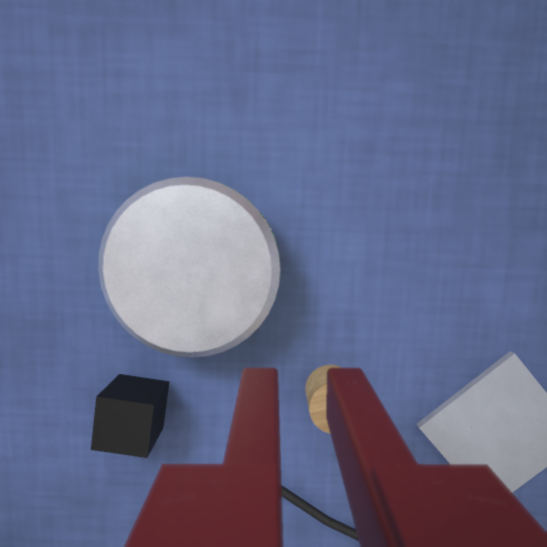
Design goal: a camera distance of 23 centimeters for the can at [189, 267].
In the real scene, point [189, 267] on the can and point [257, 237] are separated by 3.4 centimeters, point to point.
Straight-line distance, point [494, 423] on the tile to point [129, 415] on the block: 20 centimeters.
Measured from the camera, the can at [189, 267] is 17.3 centimeters away.
